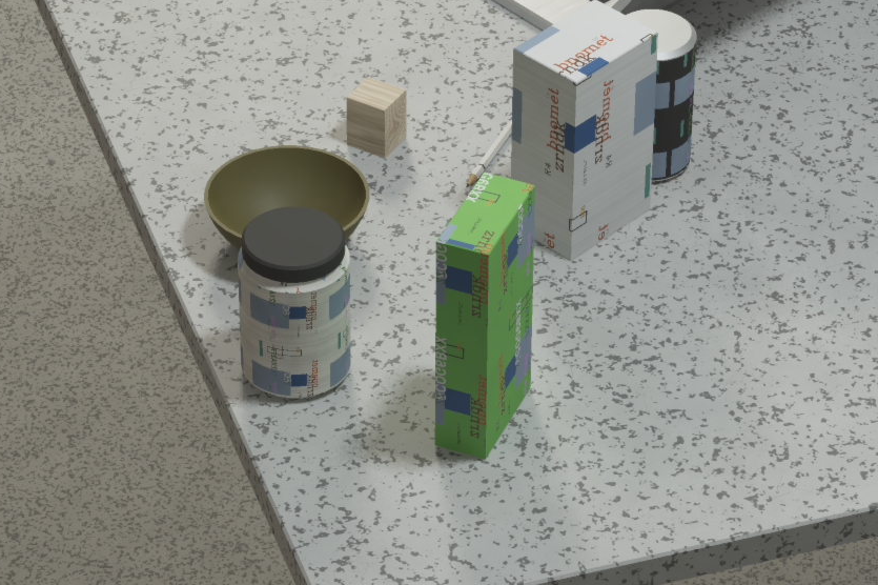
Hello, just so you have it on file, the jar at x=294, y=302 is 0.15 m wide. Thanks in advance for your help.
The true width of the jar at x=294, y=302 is 0.15 m.
